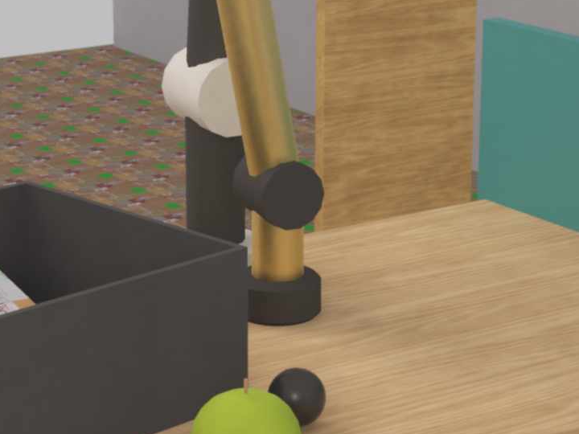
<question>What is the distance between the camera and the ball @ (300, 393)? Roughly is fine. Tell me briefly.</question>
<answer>Estimated at 1.4 metres.</answer>
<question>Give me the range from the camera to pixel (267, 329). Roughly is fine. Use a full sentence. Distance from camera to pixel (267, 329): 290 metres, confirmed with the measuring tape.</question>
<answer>It looks closer to 1.6 metres, so I'd double-check that 290 metres.</answer>
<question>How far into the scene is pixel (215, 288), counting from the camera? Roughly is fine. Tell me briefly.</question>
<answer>Roughly 1.4 metres.</answer>
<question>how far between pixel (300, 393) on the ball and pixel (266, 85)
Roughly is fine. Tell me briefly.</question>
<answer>Roughly 0.3 metres in a straight line.</answer>
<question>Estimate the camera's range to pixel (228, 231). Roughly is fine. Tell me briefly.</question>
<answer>Roughly 1.7 metres from the viewpoint.</answer>
